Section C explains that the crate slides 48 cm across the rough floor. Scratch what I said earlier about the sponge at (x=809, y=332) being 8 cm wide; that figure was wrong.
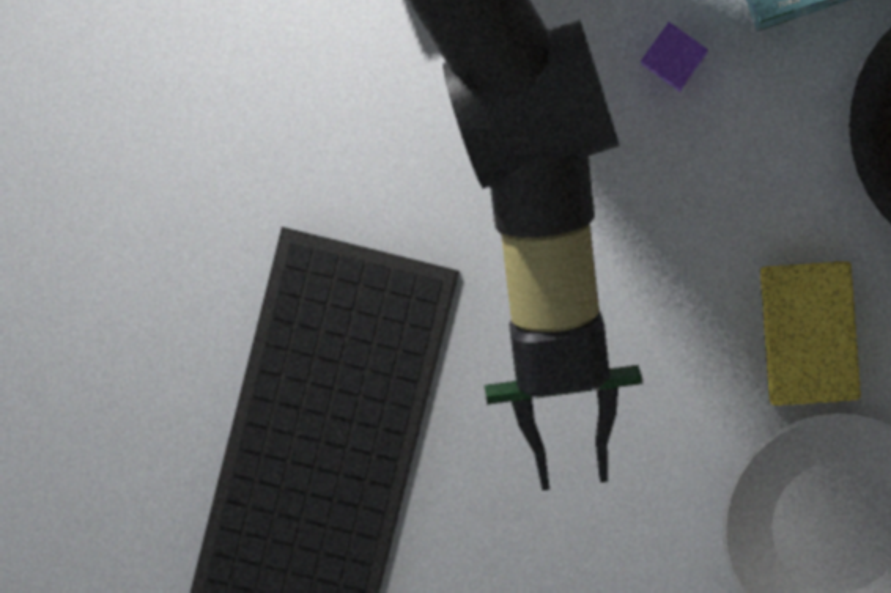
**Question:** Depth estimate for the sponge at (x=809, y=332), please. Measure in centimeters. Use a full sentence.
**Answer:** The z-distance from the camera to the sponge at (x=809, y=332) is 163 cm.

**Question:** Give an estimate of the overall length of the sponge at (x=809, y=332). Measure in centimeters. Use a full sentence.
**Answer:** The span of the sponge at (x=809, y=332) along its longest direction is 10 cm.

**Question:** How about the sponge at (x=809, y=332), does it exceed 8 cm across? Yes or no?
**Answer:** No.

